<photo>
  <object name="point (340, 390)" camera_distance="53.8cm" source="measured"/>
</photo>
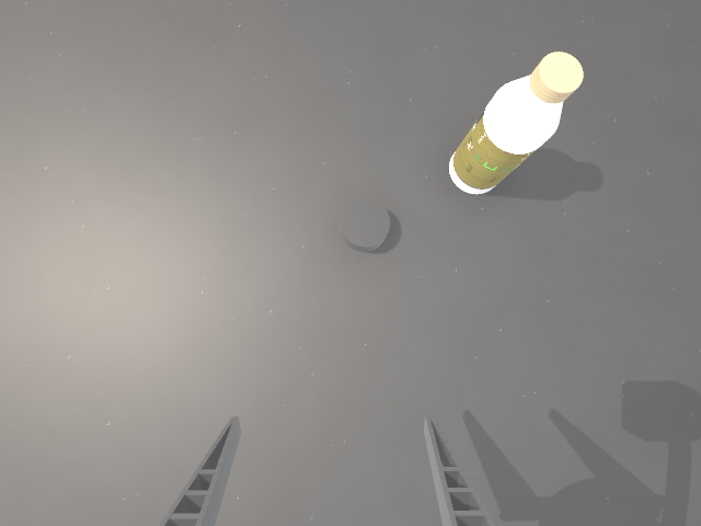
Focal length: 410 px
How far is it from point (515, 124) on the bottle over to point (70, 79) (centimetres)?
60.5
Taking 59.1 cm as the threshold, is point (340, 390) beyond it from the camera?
no
